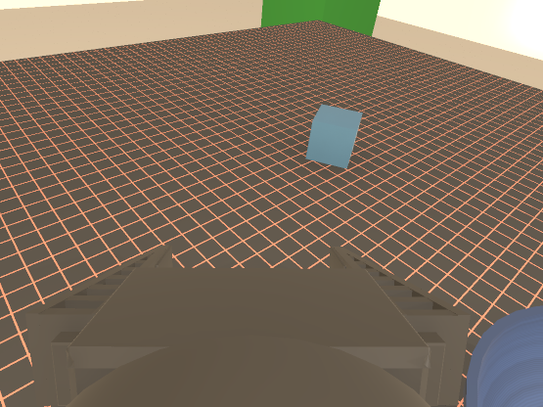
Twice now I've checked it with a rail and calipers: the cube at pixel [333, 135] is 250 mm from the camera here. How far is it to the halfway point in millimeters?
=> It works out to 125 mm.
